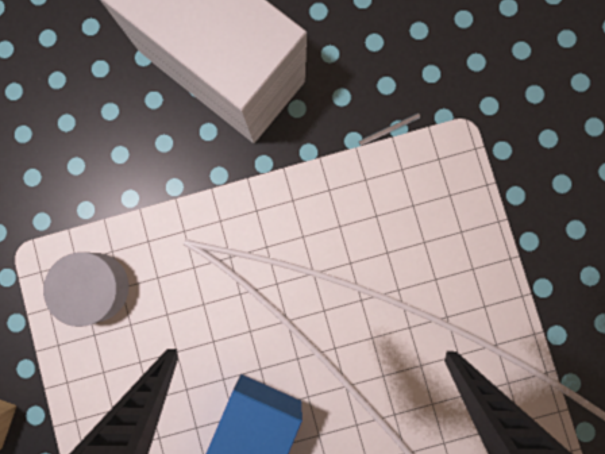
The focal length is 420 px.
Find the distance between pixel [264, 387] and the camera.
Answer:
30.5 cm
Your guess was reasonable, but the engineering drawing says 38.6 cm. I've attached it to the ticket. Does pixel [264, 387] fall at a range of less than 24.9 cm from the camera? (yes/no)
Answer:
no
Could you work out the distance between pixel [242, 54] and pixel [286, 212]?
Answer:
14.9 cm
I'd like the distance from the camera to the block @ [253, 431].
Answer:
34.3 cm
